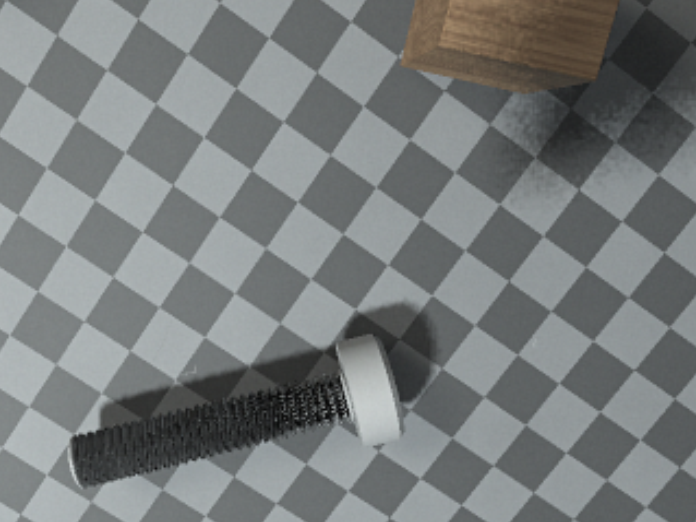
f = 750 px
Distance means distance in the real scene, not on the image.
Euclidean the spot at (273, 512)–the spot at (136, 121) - 16 centimeters.
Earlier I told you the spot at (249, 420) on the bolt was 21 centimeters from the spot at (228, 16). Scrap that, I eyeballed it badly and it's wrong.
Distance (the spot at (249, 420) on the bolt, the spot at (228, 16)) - 14 centimeters.
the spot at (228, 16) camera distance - 26 centimeters.
